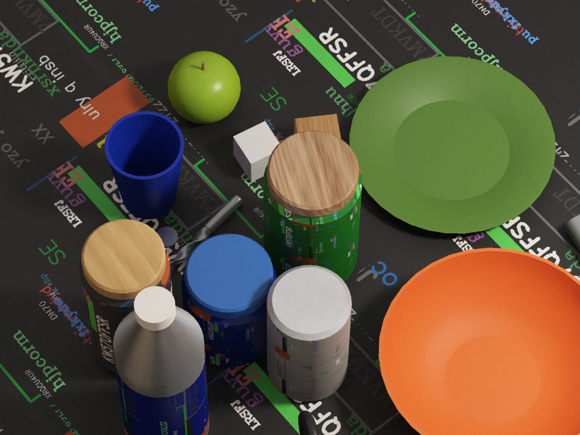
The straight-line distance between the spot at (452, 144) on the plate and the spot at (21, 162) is 0.37 m.
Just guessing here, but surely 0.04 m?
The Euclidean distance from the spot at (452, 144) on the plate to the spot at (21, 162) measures 0.37 m.
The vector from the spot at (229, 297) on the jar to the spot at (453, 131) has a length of 0.3 m.
